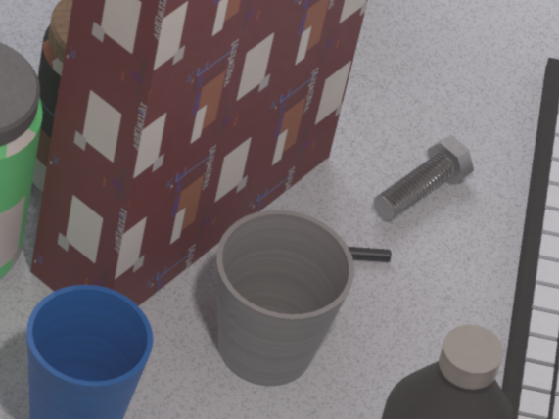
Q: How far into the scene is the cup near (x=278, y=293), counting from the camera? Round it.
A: about 7 feet
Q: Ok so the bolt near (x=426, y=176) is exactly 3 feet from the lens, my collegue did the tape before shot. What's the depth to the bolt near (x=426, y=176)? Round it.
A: 3 feet
